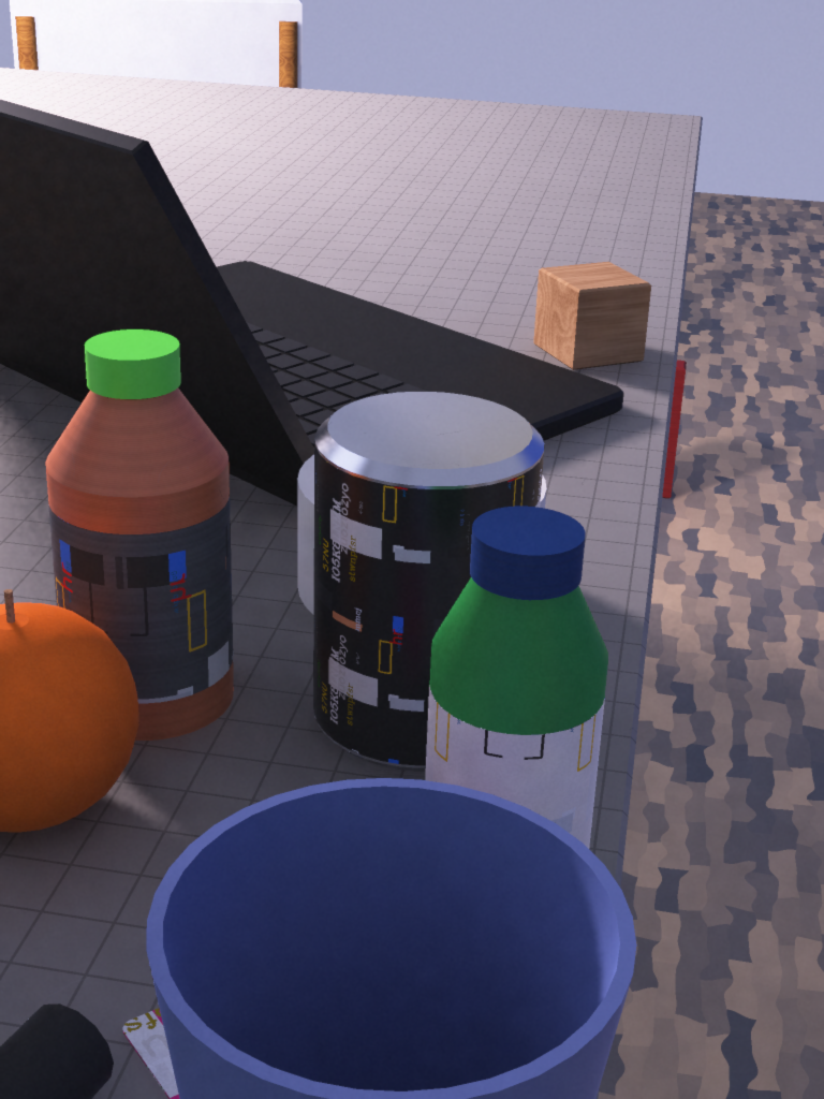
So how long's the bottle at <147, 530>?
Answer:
13.8cm
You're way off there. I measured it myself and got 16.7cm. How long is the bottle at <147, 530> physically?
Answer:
16.7cm
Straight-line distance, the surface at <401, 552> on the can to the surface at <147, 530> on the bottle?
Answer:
10cm
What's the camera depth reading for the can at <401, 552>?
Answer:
57.5cm
